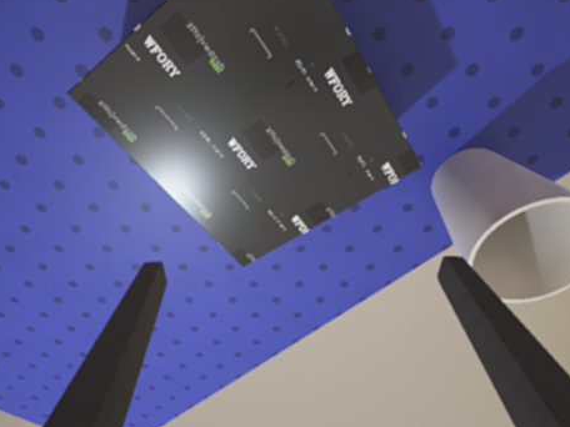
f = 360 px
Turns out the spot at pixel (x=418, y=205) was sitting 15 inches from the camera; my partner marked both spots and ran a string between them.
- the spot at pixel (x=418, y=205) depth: 15 inches
